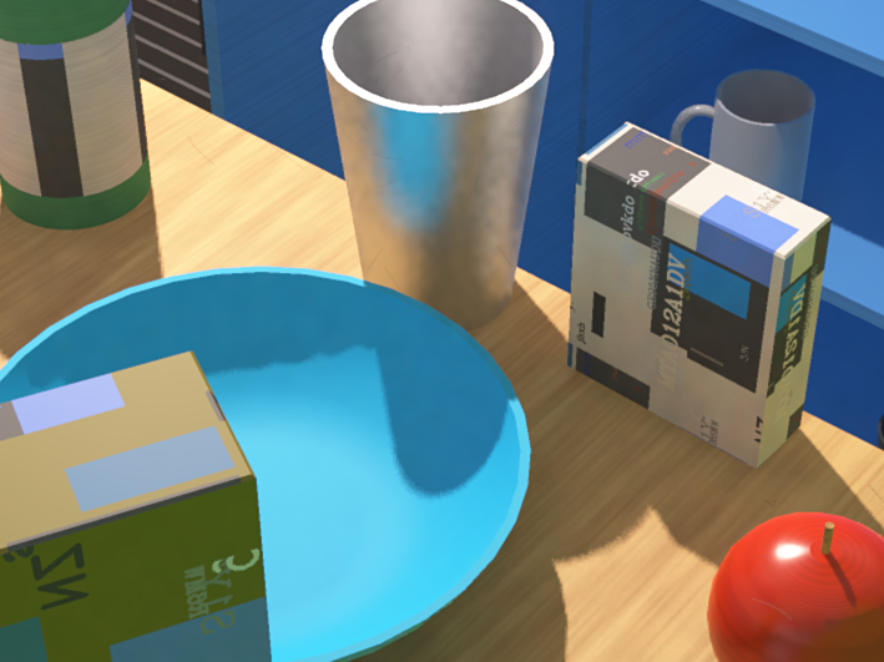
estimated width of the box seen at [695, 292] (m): 0.083
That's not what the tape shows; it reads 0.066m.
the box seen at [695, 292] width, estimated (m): 0.066
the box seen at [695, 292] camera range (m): 0.515
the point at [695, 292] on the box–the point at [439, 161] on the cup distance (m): 0.072
